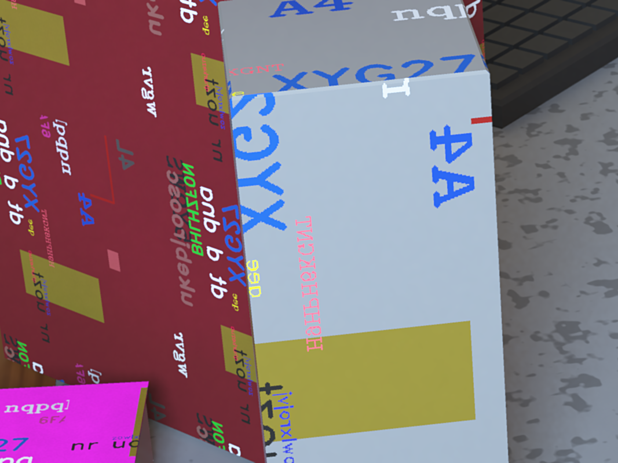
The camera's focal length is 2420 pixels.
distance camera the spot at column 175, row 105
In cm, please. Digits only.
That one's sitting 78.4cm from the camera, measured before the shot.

78.4

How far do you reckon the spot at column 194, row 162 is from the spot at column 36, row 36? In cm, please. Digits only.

7.6

